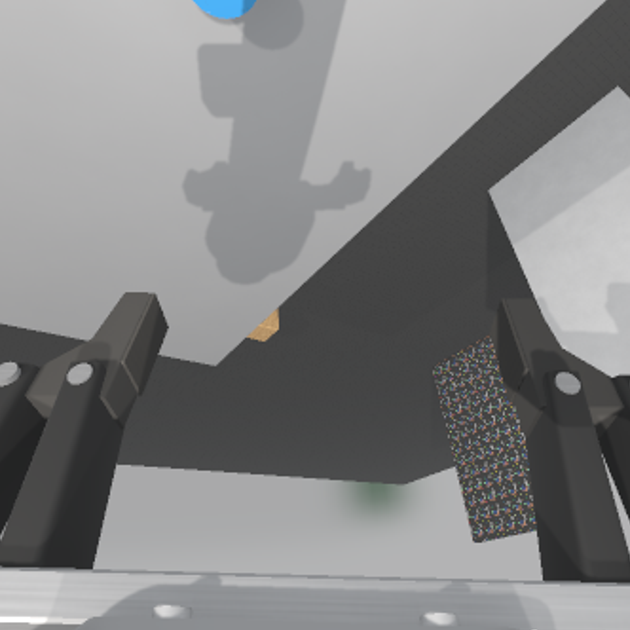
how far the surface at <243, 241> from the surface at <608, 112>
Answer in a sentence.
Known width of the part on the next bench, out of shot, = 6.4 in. My estimate is 55.9 in.
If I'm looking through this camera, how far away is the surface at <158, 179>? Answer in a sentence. It's roughly 14.2 in from the lens.
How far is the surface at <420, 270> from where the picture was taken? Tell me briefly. 81.3 in or so.
